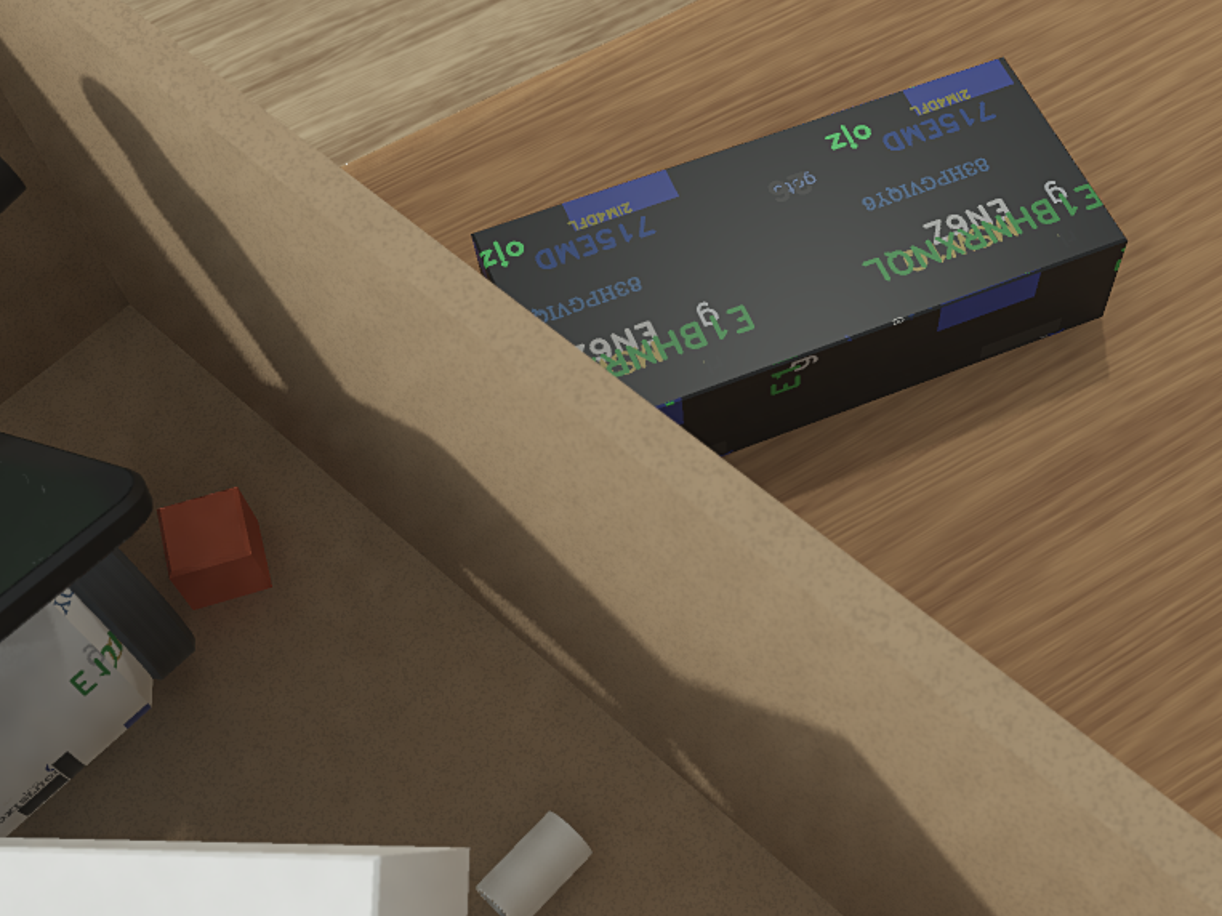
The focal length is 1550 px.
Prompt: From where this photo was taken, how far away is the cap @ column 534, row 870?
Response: About 395 millimeters.

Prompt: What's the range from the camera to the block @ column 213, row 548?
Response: About 429 millimeters.

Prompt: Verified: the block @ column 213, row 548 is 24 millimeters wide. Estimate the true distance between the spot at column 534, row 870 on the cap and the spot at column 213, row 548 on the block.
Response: About 120 millimeters.

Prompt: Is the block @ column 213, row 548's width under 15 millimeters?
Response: Nope.

